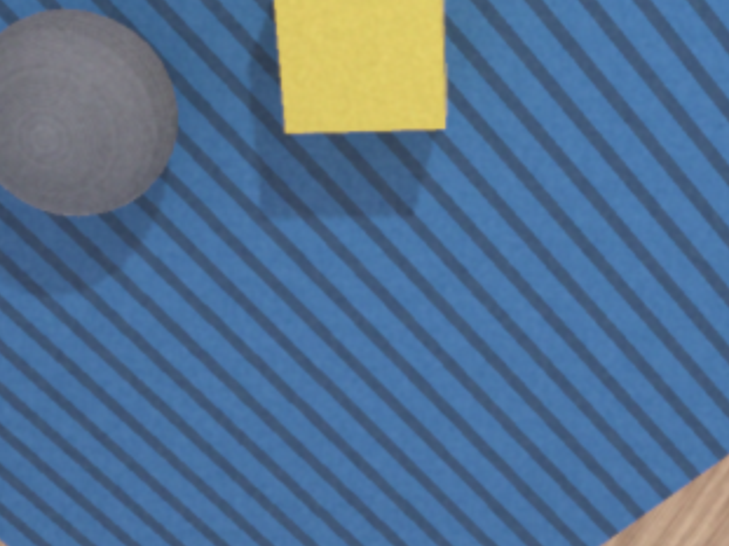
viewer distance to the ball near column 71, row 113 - 33.7 centimetres
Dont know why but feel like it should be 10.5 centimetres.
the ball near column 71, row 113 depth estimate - 33.7 centimetres
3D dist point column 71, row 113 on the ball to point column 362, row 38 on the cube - 7.8 centimetres
